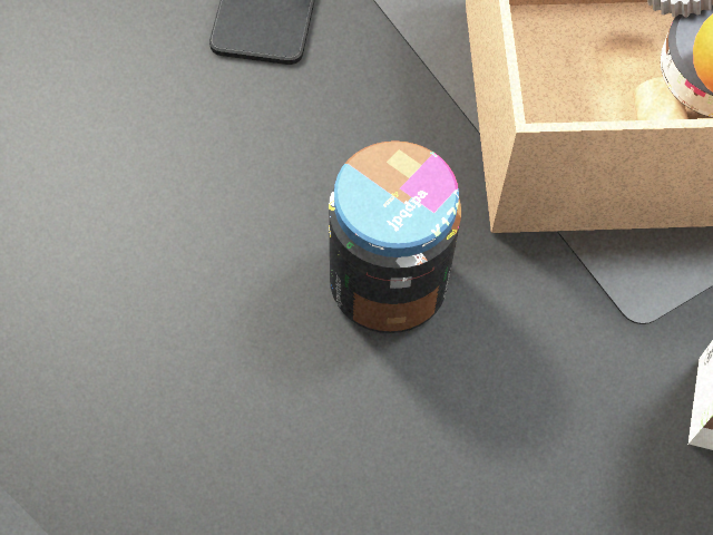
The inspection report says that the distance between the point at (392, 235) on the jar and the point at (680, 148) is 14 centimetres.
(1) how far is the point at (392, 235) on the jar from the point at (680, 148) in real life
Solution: 14 centimetres.
